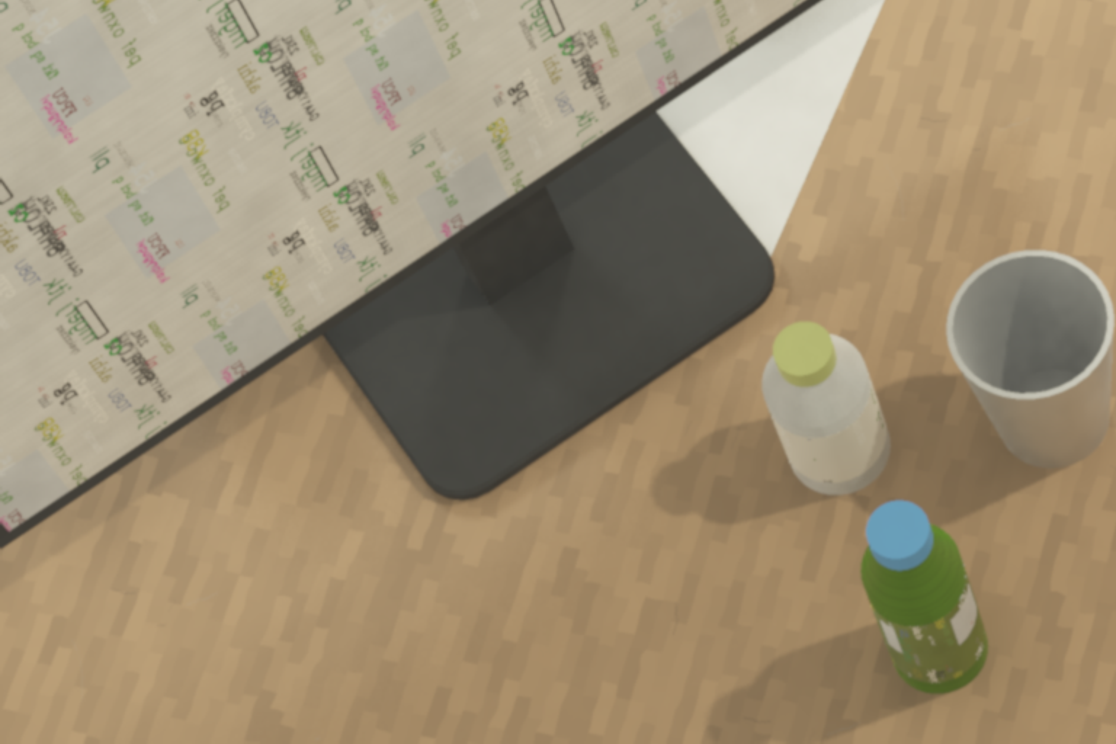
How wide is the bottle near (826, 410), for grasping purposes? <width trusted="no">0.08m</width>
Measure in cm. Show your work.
Depth ~ 189.8 cm
Endpoints: (775, 424), (874, 391)
Size in the image = sqrt((874 - 775)**2 + (424 - 391)**2) = 104 px
Focal length ~ 3790 px
Actual size = depth * size in the image / focal length = 189.8 * 104 / 3790 = 5.2 cm
